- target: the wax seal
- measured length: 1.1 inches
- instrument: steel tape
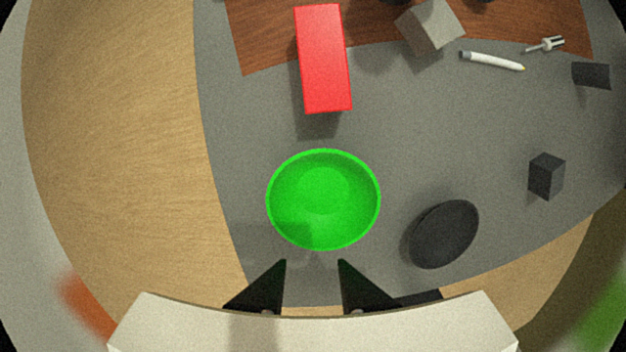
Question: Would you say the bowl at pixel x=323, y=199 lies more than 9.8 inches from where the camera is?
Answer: No

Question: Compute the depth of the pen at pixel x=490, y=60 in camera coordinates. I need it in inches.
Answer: It's 5.7 inches away.

